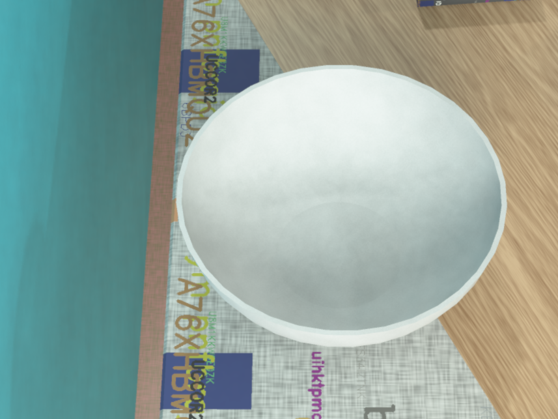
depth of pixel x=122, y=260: 1515 millimetres
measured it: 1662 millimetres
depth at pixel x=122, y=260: 1662 millimetres
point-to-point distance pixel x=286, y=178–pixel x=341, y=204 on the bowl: 41 millimetres
